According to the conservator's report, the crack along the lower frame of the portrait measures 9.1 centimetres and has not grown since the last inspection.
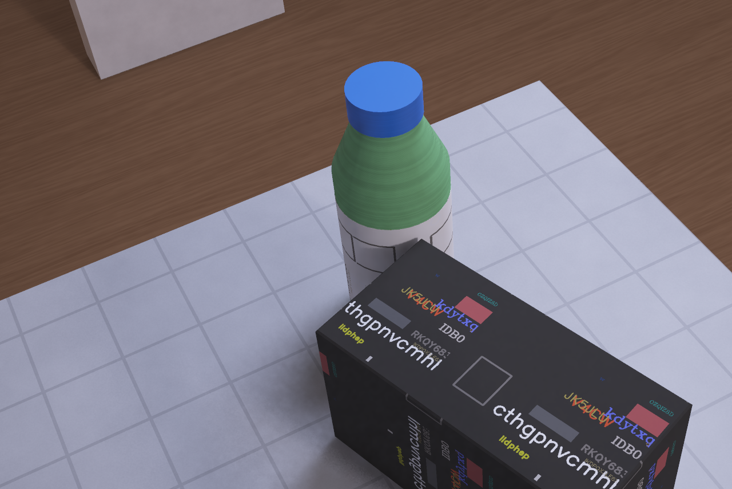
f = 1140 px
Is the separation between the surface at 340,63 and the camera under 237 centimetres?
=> yes
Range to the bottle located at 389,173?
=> 44 centimetres
